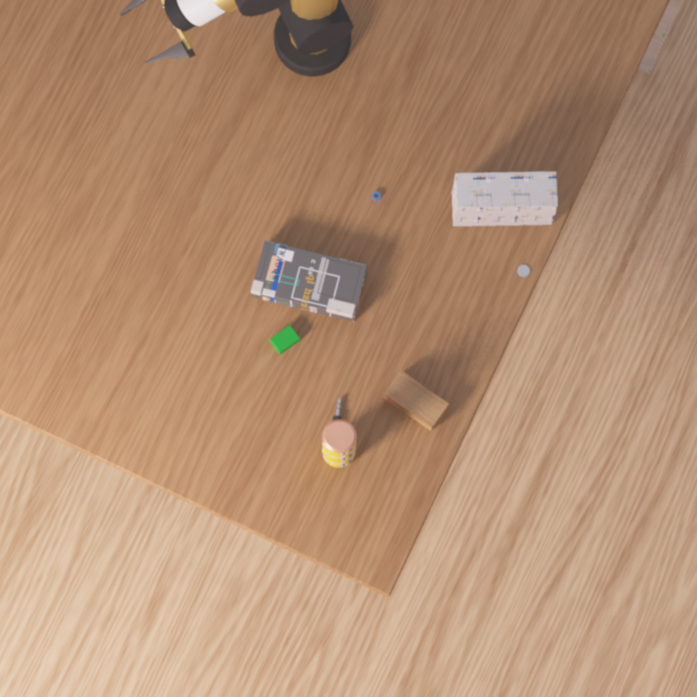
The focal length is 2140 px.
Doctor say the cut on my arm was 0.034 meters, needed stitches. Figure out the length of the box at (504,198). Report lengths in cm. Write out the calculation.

Depth ≈ 343.8 cm
Opposite edges: (452, 199), (557, 197)
Span in the image = √((557 − 452)² + (199 − 197)²) = 105 px
Real span = depth × span in the image ÷ focal length = 343.8 × 105 ÷ 2140 = 16.9 cm
